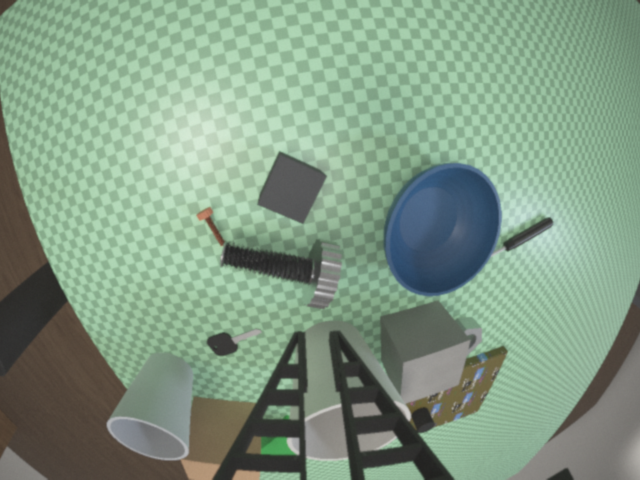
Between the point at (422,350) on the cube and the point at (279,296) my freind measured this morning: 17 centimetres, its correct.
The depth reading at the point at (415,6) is 22 centimetres.
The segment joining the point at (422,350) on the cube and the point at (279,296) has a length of 17 centimetres.
